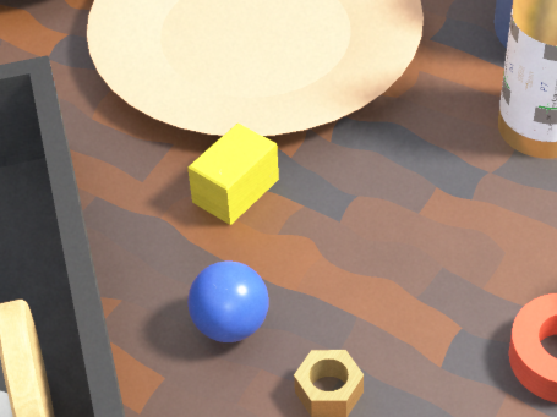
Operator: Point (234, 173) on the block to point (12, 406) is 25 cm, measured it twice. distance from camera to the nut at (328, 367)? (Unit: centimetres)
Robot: 82.1 cm
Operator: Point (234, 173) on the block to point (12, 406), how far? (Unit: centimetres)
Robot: 25 cm
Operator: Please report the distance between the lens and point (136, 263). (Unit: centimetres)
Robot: 89.6 cm
